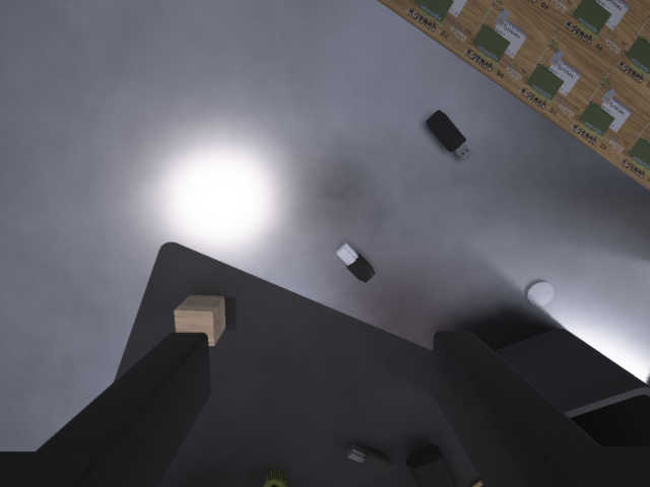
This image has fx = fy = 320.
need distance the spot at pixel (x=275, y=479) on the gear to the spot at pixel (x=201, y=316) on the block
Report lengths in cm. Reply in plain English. About 19.9 centimetres, straight-line.
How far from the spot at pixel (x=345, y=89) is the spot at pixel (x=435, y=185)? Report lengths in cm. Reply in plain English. About 10.4 centimetres.
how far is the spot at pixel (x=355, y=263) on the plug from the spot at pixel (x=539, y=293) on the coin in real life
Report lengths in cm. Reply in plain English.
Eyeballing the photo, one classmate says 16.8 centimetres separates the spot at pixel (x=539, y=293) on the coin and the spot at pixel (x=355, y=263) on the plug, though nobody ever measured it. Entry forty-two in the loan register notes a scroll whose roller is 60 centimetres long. It comes to 16.9 centimetres.
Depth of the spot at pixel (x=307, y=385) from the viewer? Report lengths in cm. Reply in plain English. Depth: 30.5 centimetres.
